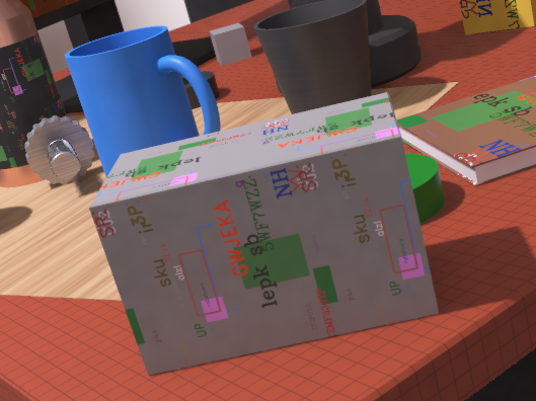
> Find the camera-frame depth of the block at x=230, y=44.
approximately 97 cm
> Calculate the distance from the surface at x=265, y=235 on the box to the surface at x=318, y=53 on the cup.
approximately 30.1 cm
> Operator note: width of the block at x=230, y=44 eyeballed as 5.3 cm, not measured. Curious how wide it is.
approximately 3.3 cm
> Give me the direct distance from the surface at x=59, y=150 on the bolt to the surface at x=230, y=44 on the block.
approximately 34.3 cm
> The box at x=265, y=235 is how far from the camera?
approximately 38.5 cm
